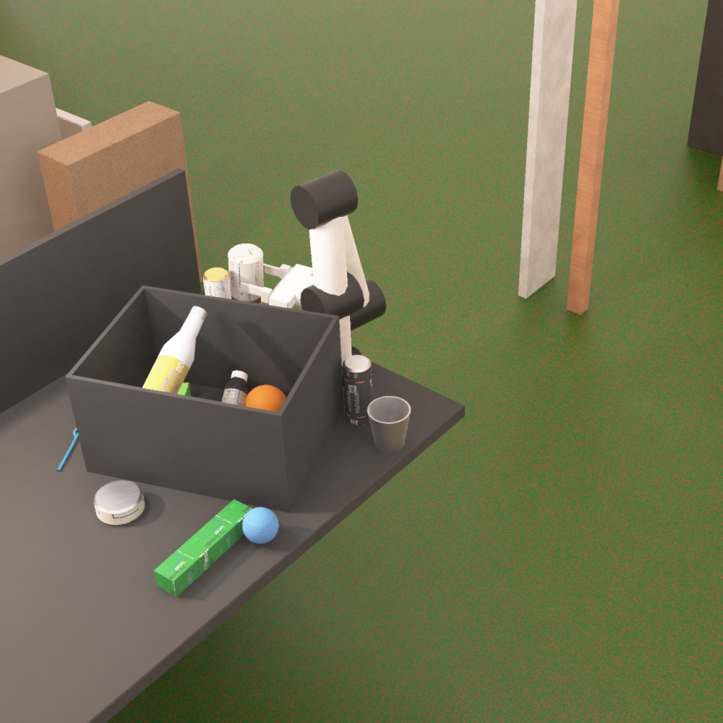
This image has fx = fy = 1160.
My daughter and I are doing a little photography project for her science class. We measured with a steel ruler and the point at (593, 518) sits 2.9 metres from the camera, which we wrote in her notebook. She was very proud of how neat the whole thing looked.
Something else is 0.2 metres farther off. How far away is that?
3.1 metres
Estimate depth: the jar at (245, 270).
2.4 metres
